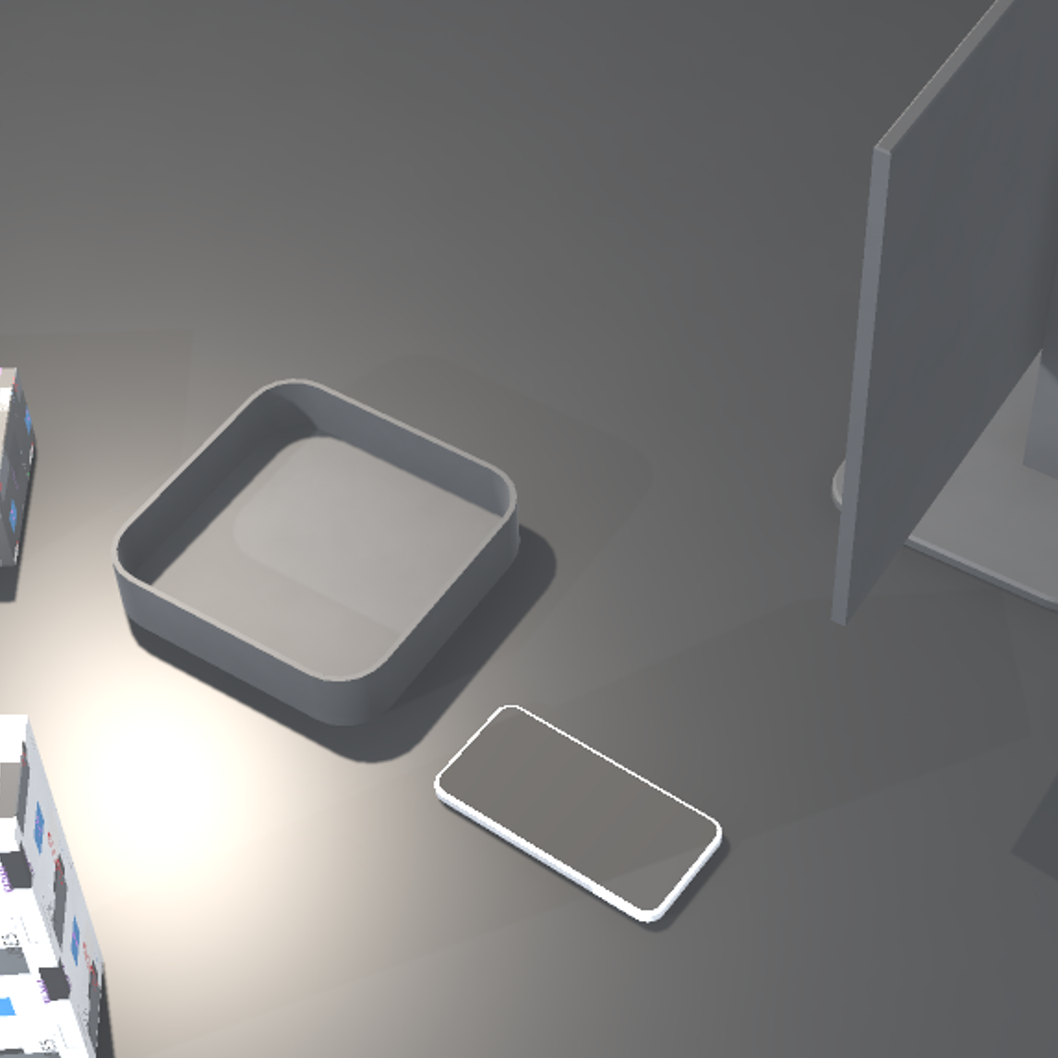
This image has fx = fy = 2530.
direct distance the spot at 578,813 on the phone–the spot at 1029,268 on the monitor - 0.36 metres
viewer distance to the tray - 1.43 metres
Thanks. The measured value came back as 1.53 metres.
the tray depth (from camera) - 1.53 metres
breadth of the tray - 0.2 metres
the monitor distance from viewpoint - 1.39 metres
